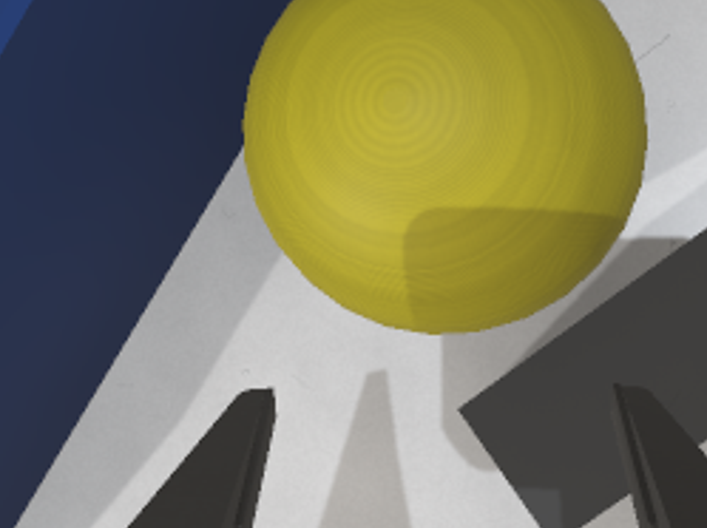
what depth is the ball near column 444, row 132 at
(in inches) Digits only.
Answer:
5.9
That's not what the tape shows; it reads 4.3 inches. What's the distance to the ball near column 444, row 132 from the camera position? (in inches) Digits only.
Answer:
4.3
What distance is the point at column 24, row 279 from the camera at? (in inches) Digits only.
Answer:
5.3
